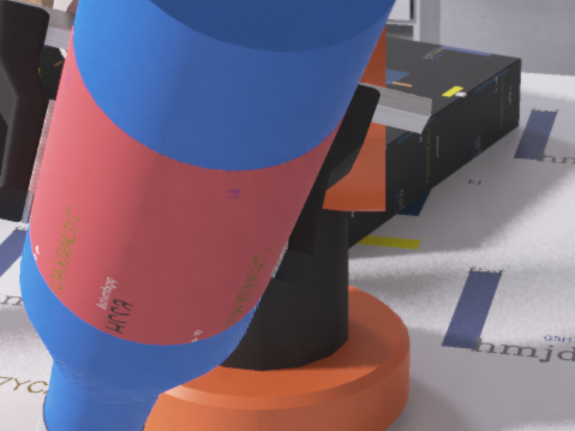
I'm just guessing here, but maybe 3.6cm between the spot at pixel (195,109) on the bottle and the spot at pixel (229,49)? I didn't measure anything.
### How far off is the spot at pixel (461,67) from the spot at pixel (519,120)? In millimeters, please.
Looks like 63 mm.

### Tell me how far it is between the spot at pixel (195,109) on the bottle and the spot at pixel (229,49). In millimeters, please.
Just about 21 mm.

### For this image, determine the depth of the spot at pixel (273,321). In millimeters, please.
800 mm.

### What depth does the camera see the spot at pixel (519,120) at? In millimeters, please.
Approximately 1194 mm.

